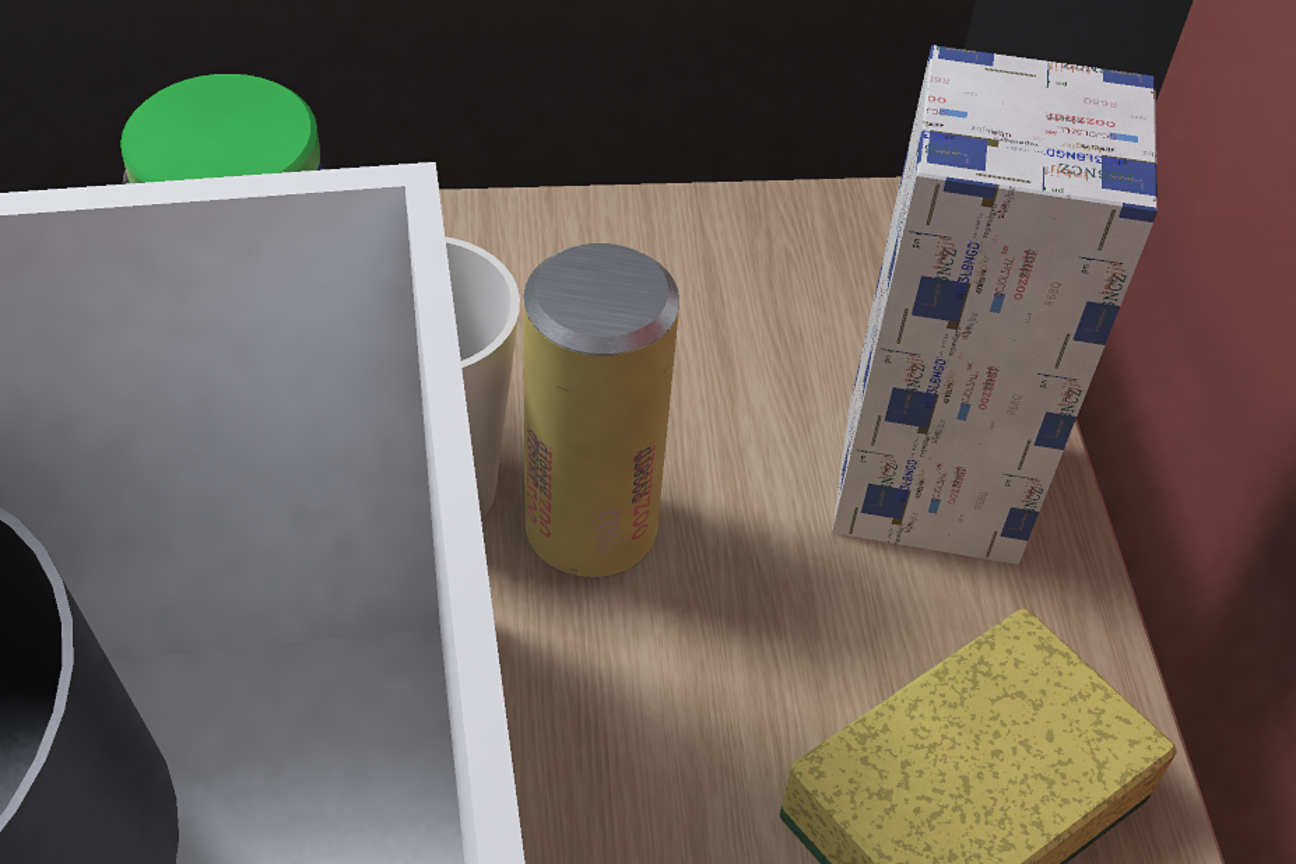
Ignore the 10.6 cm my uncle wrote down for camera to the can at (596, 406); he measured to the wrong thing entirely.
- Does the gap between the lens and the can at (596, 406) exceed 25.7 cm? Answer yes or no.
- yes
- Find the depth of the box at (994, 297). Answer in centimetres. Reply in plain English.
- 54.9 cm, roughly.
